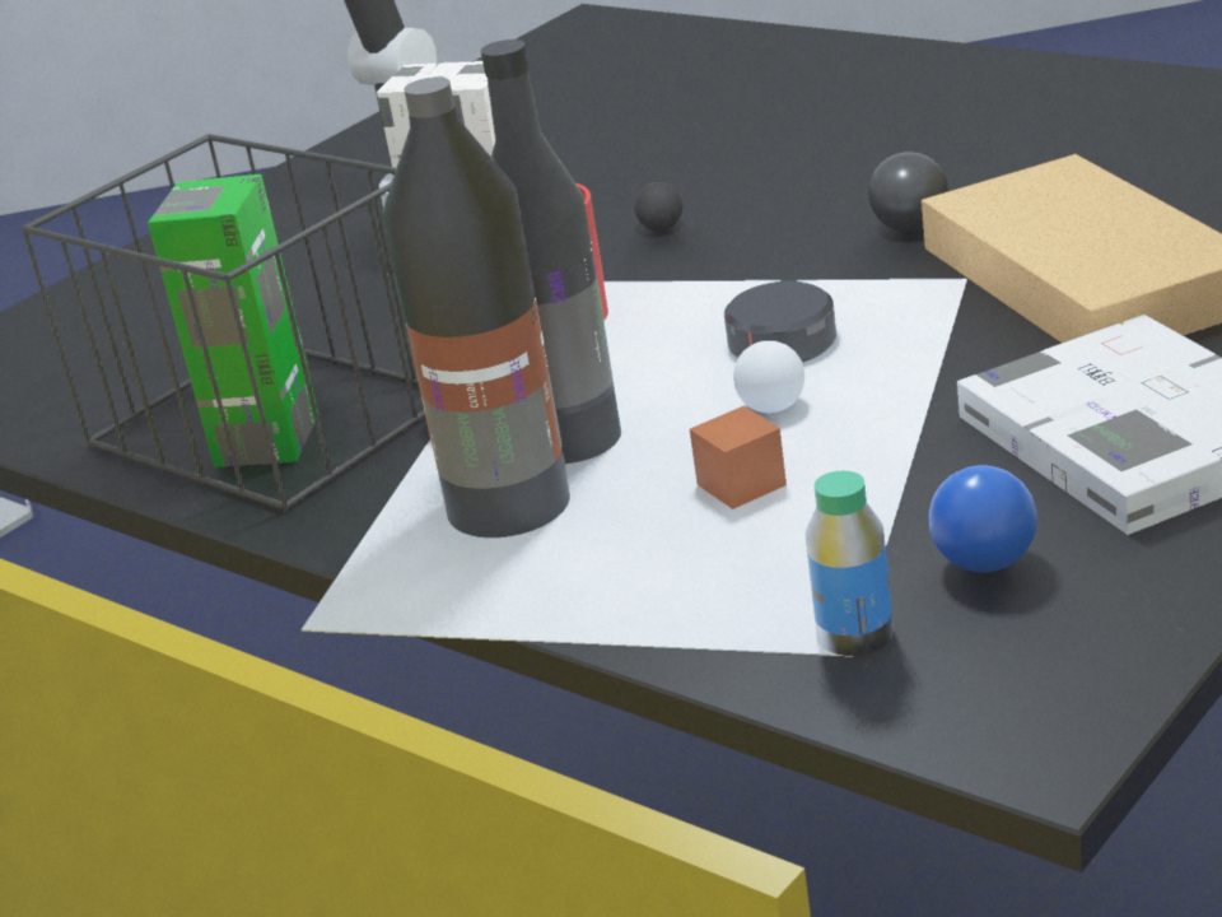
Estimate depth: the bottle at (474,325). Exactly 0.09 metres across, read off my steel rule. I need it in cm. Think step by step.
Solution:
True size ≈ 9.0 cm, as given
Edge pixels: (405, 319), (534, 293)
Size in the image = √((534 − 405)² + (319 − 293)²) = 132 px
Focal length ≈ 2100 px
Distance from the camera = focal length × true size ÷ size in the image = 2100 × 9.0 ÷ 132 = 143.2 cm
